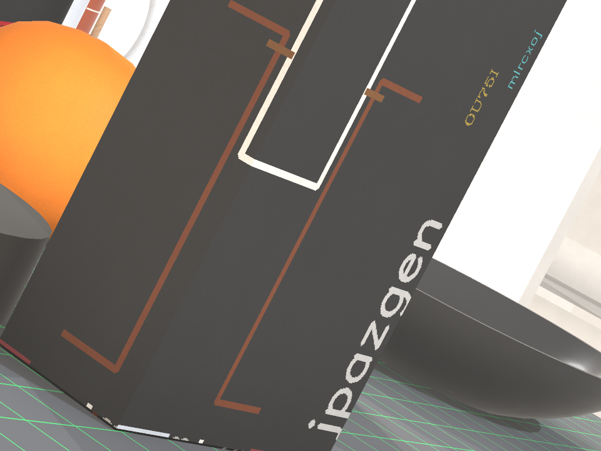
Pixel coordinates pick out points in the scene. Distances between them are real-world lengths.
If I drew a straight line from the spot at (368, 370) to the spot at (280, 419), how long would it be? 1.3 inches.
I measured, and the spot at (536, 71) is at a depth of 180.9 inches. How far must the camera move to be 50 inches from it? 130.9 inches.
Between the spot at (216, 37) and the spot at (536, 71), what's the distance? 164.3 inches.
